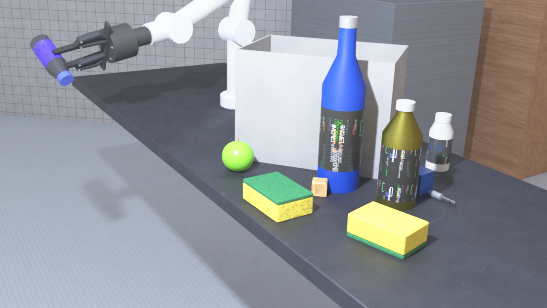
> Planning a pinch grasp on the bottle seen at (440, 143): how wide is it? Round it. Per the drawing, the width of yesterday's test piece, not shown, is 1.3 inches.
2 inches
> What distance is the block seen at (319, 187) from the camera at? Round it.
Around 40 inches.
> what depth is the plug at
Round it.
It's about 40 inches away.
